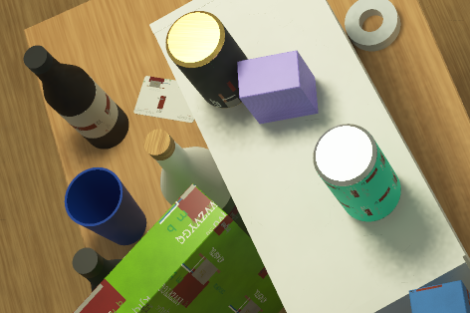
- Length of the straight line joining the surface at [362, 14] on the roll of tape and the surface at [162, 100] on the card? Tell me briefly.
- Roughly 0.29 meters in a straight line.
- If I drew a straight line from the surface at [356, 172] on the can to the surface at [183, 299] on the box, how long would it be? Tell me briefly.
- Close to 0.28 meters.
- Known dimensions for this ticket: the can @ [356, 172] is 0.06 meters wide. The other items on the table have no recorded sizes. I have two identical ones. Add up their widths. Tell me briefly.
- That would be 0.12 meters.
